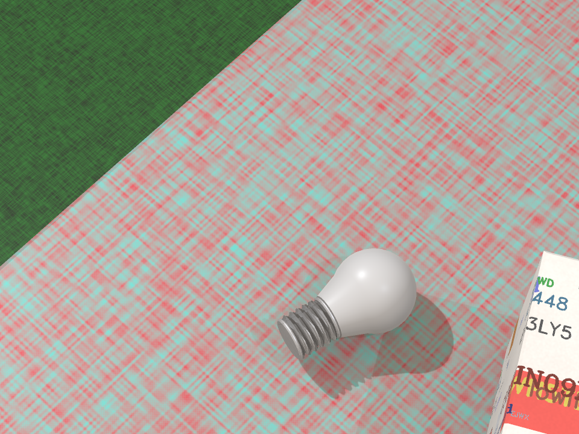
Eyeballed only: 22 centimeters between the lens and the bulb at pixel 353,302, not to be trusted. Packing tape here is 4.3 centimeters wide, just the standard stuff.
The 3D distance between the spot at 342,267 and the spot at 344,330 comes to 1.8 centimeters.
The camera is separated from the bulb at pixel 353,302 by 40.8 centimeters.
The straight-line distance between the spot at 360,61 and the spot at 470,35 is 3.9 centimeters.
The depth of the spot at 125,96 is 141.1 centimeters.
